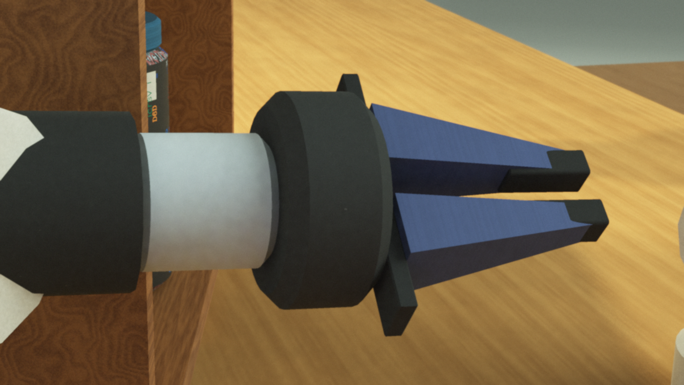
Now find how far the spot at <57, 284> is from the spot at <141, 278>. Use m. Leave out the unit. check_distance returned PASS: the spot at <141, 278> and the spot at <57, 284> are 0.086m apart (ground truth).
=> 0.086
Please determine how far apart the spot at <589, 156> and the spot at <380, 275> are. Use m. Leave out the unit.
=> 0.603
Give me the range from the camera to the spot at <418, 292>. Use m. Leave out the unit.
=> 0.664
